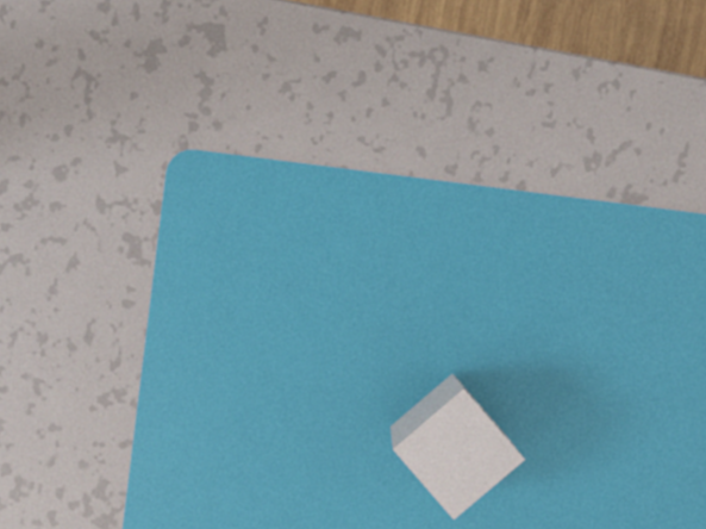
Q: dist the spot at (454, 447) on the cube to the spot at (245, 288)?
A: 11.8 cm
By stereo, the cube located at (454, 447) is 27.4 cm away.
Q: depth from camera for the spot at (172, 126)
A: 31.6 cm
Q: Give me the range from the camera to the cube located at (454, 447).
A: 27.4 cm
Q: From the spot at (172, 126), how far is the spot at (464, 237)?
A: 14.5 cm
